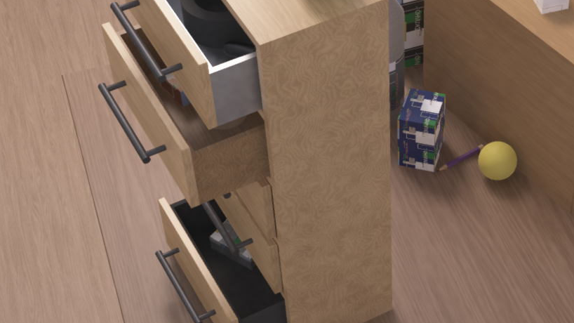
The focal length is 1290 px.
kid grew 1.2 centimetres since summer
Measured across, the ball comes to 6 centimetres.
